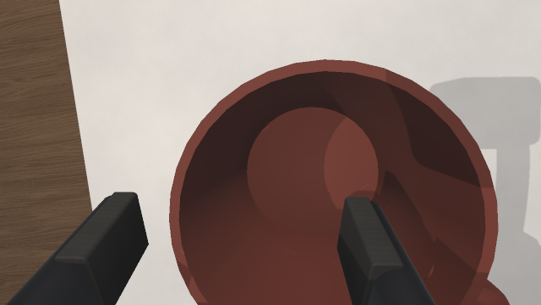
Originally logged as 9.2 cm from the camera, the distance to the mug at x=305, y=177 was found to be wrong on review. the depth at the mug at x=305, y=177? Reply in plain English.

The scene depth at the mug at x=305, y=177 is 17.3 cm.

